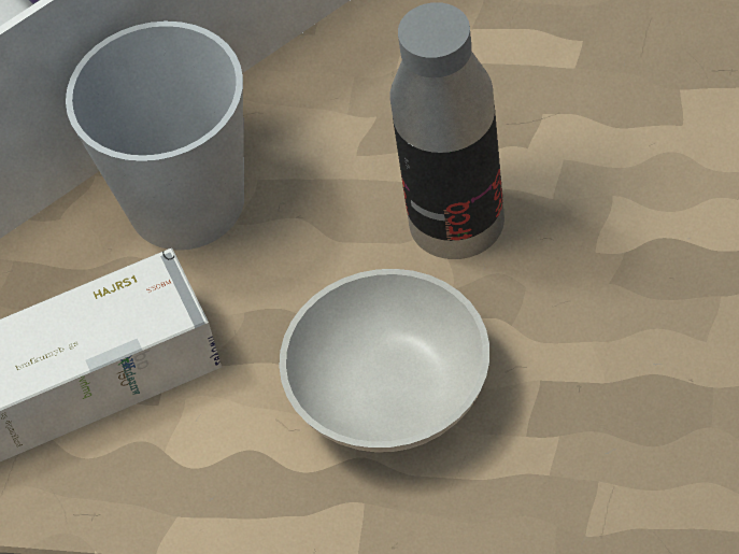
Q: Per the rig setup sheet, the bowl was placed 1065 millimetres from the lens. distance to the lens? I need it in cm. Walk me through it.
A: Distance from the camera = 106.5 cm, as given
There's nothing to calculate: the depth is 106.5 cm.
